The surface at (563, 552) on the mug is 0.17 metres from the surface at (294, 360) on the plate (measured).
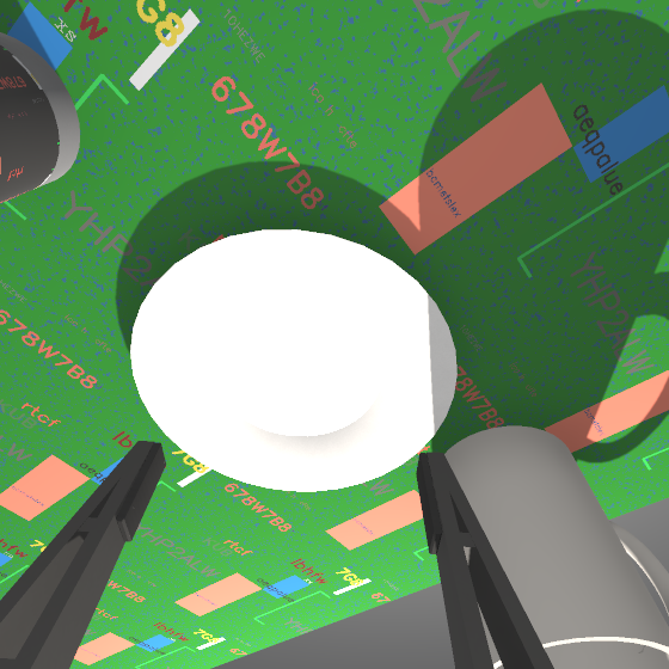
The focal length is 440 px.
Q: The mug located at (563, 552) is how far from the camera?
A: 0.217 metres
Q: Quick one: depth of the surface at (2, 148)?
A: 0.157 metres
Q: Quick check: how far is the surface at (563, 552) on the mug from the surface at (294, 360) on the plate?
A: 0.17 metres
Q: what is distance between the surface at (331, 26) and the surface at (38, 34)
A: 0.121 metres
